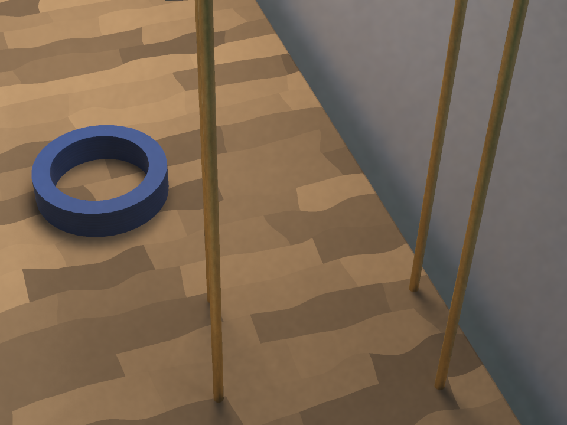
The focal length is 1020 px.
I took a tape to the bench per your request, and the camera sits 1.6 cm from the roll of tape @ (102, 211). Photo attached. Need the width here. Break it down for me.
1.6 cm can't be right, so I'll go by the picture.
Distance ≈ 76.7 cm
Opposite edges: (33, 189), (167, 172)
Size in the image = √((167 - 33)² + (189 - 172)²) = 135 px
Real size = distance · size in the image / focal length = 76.7 · 135 / 1020 = 10.2 cm
